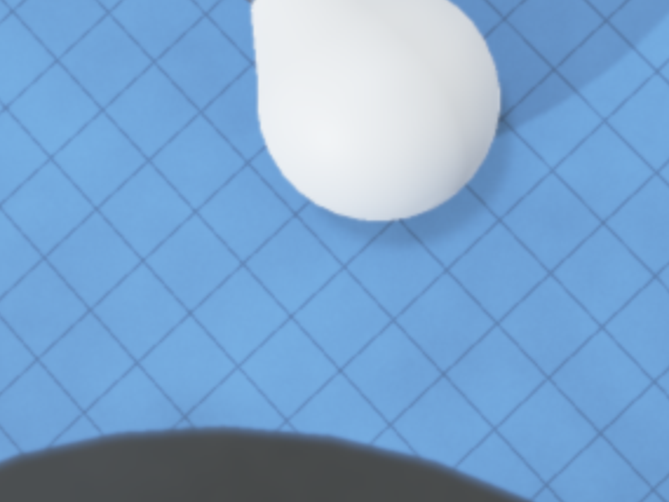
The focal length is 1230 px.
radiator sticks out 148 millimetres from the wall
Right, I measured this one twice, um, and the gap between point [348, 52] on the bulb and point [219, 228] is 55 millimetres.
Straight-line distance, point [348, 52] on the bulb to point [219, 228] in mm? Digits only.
55
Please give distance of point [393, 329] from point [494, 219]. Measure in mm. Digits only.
27
